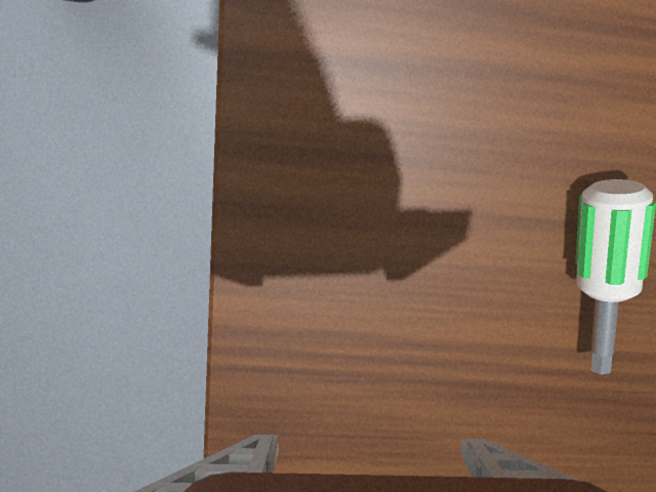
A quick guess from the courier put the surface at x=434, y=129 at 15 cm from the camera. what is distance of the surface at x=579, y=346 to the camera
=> 24.3 cm
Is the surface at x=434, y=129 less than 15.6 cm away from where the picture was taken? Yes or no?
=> No
